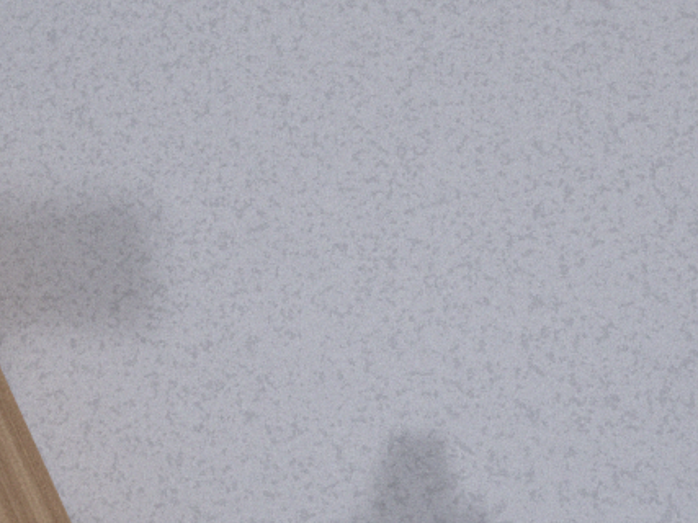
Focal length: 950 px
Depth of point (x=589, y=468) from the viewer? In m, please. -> About 0.197 meters.
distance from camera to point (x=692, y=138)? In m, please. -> I'd say 0.217 meters.
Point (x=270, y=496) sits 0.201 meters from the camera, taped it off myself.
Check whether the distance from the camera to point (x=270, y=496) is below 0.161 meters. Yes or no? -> No.
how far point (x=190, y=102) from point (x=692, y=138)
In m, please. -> Straight line: 0.115 meters.
